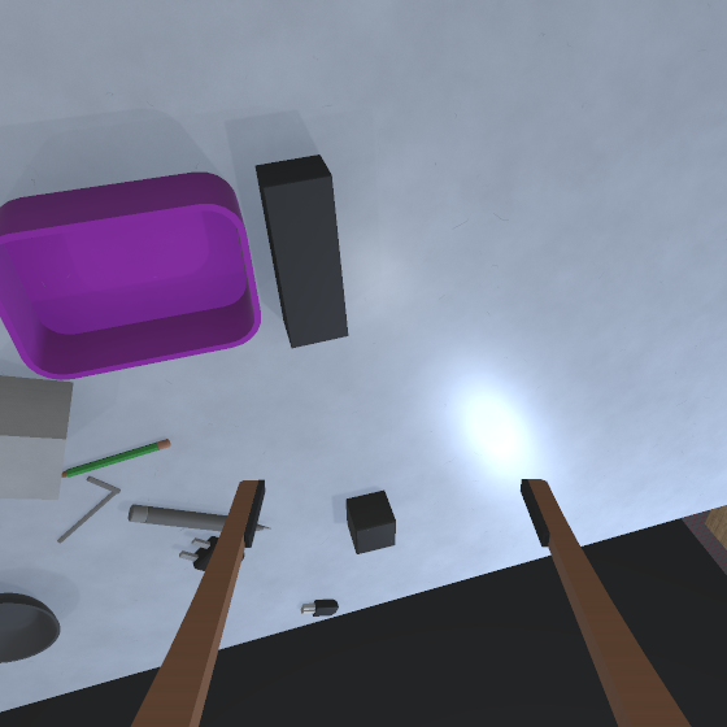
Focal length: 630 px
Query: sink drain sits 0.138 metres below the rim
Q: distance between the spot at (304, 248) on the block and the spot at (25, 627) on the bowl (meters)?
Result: roughly 0.512 metres
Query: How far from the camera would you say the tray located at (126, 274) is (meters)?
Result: roughly 0.446 metres
